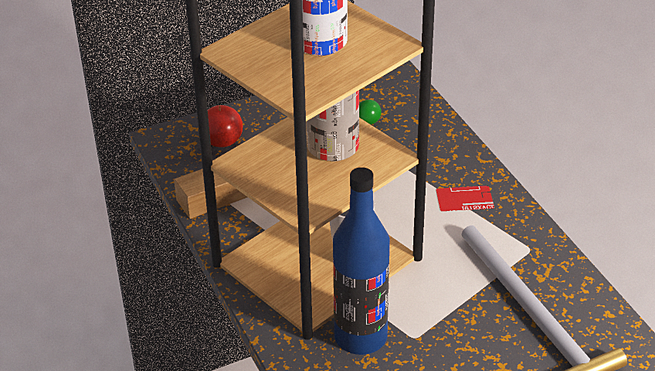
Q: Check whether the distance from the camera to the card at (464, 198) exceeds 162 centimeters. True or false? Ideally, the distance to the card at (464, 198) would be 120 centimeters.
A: true
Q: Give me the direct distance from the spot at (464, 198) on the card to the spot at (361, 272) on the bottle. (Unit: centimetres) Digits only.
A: 40
